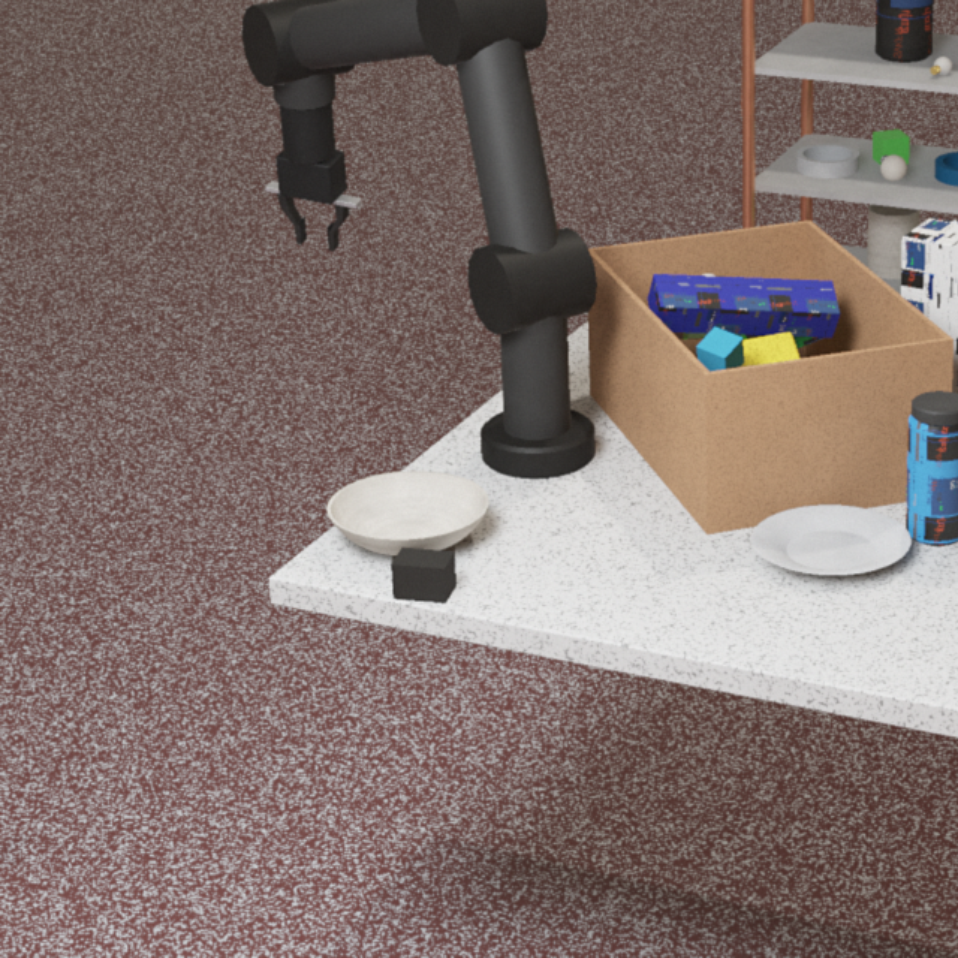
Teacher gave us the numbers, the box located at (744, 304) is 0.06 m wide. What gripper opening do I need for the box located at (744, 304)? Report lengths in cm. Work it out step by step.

True span ~ 6.0 cm (given)
There's nothing to calculate: the width is 6.0 cm.
